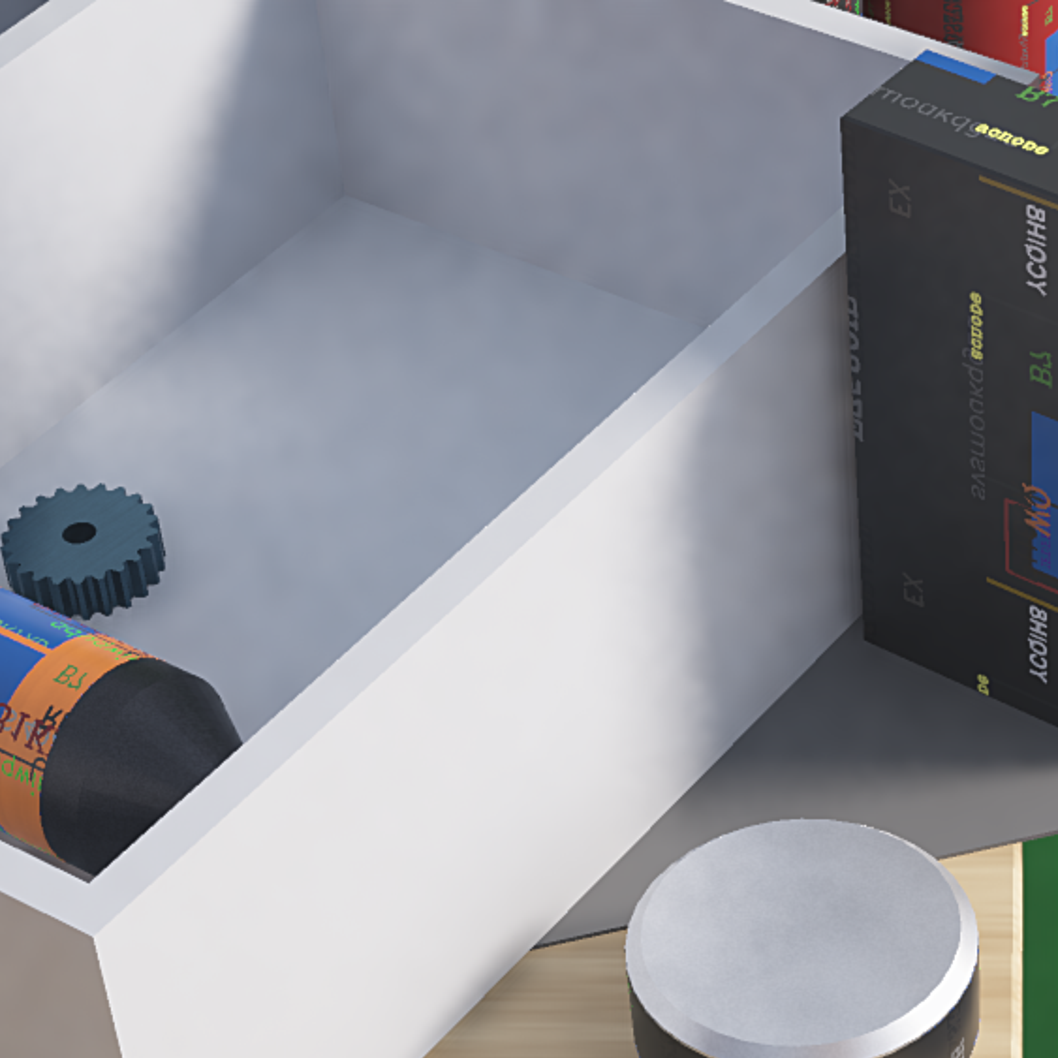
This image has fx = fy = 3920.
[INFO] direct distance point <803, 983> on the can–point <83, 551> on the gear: 28 cm
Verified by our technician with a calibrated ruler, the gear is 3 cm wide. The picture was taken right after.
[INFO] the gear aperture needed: 3 cm
